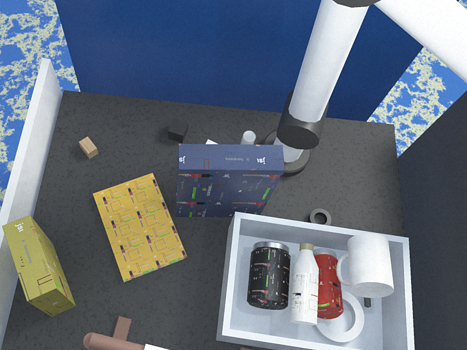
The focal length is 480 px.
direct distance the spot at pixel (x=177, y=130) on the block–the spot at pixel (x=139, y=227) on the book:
26.8cm.
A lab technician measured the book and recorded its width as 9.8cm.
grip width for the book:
9.8cm.
